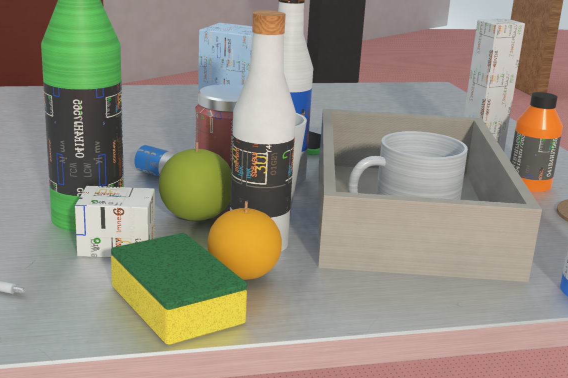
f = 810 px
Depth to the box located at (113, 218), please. 76.3cm.
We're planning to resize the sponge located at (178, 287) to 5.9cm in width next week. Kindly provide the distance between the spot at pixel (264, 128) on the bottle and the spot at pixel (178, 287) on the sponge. 18.2cm.
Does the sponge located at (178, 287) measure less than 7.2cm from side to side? No.
